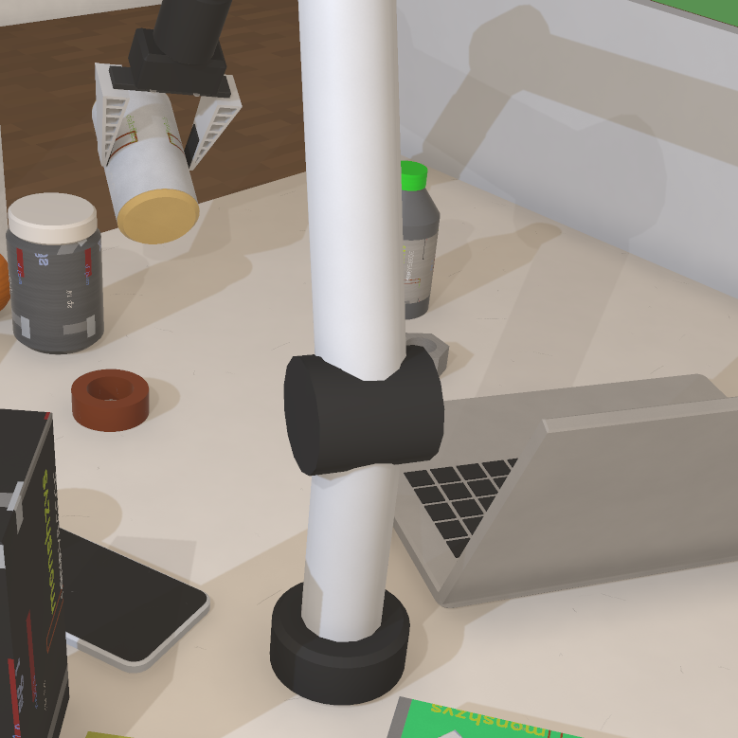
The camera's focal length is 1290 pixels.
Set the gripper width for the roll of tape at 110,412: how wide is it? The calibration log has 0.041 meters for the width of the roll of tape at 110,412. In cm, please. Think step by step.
Physical size ~ 4.1 cm (as stated)
Answer: 4.1 cm
